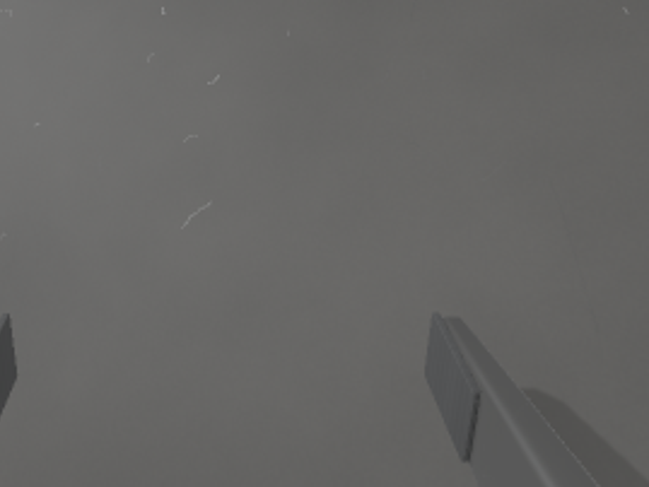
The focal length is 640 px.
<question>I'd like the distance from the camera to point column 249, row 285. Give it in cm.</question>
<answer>13.6 centimeters</answer>
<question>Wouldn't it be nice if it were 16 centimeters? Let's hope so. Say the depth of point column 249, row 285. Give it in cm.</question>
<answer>13.6 centimeters</answer>
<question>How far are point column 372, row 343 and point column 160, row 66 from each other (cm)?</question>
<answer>8.6 centimeters</answer>
